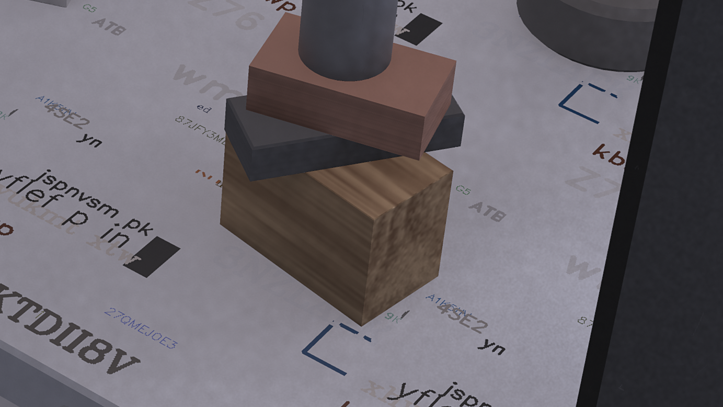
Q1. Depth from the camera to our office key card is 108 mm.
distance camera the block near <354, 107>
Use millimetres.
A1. approx. 893 mm

